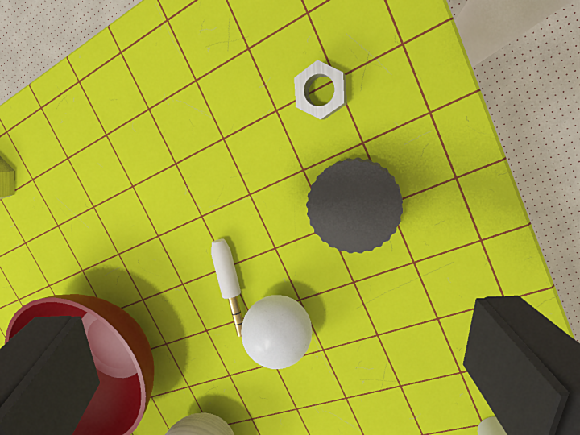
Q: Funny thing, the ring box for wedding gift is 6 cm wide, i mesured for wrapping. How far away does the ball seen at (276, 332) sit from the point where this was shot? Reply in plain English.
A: It's about 21 cm away.
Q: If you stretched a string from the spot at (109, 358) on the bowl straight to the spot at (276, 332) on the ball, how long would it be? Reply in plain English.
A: Roughly 17 cm in a straight line.
